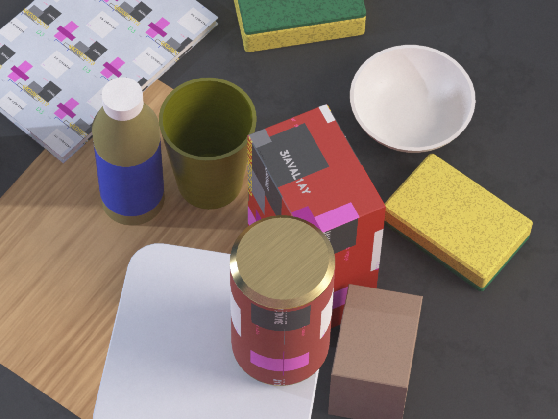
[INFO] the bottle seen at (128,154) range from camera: 1.53 m
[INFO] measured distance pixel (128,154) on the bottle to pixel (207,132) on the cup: 0.12 m
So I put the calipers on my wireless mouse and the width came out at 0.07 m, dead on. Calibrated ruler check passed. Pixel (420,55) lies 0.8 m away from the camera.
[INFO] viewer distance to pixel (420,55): 0.8 m
